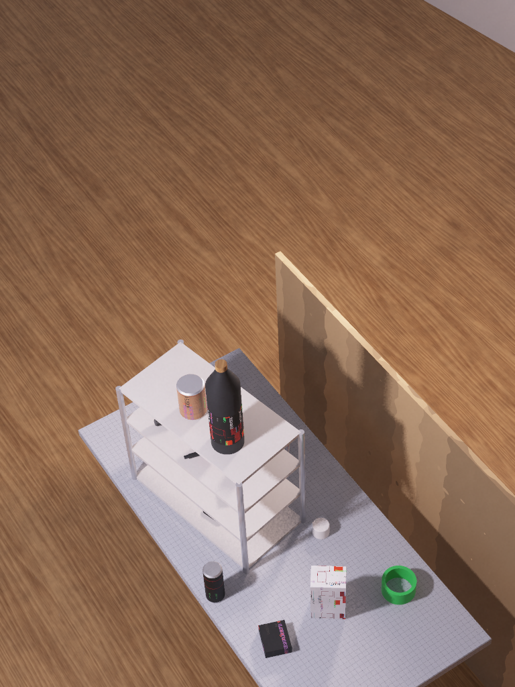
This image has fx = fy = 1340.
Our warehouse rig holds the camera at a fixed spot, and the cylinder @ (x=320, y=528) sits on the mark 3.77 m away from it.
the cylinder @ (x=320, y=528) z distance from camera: 3.77 m
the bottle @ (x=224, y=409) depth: 3.35 m
